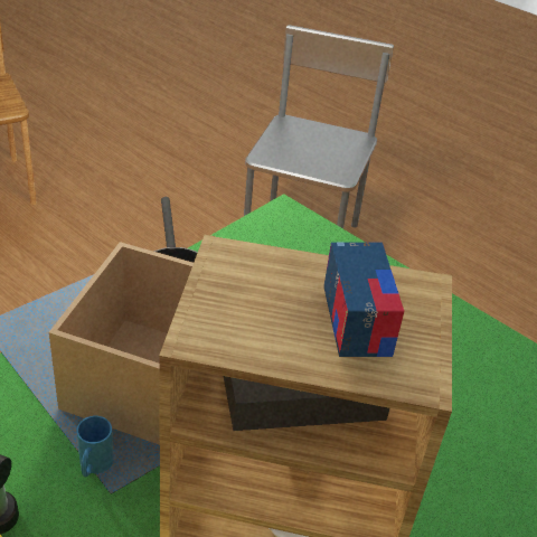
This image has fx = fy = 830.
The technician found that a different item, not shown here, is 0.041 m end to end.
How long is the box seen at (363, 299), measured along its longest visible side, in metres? Roughly 0.147 m.
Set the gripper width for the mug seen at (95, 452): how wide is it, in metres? Roughly 0.064 m.
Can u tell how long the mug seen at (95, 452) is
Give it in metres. Roughly 0.107 m.
